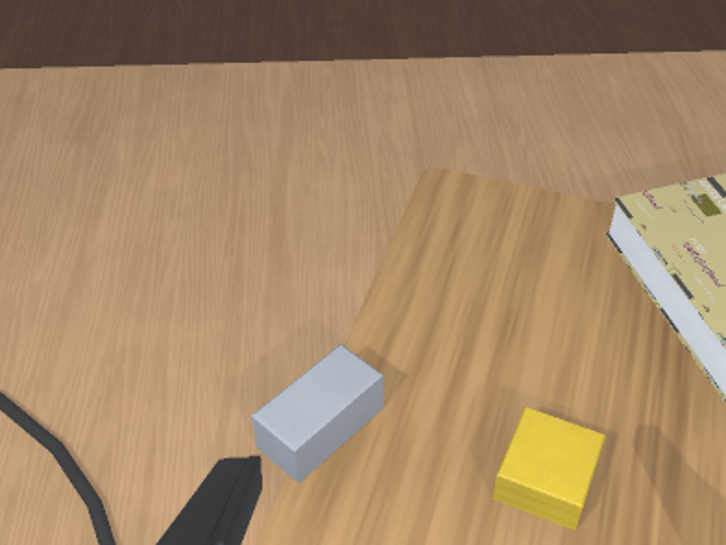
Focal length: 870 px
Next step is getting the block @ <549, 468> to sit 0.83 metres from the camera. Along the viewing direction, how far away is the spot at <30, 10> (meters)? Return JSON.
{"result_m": 2.516}
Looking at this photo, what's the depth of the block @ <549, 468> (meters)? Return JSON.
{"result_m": 0.357}
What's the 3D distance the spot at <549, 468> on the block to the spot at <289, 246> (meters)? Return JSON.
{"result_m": 0.196}
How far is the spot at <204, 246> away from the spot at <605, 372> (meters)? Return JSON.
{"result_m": 0.223}
